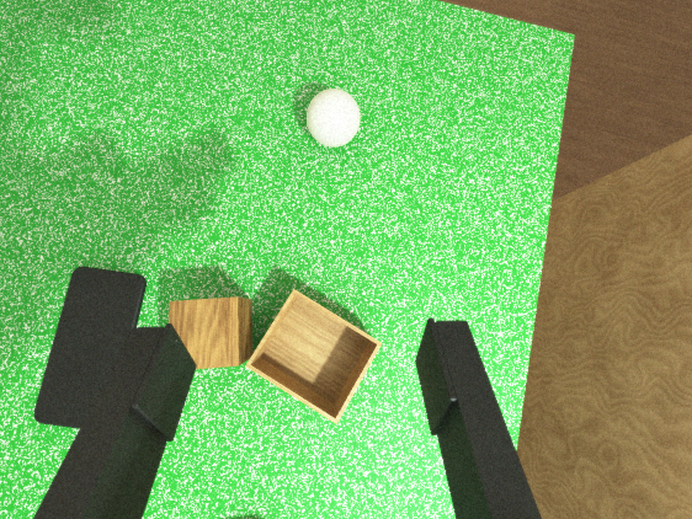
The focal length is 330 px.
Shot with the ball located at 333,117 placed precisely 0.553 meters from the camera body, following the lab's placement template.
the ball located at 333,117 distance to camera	0.553 meters.
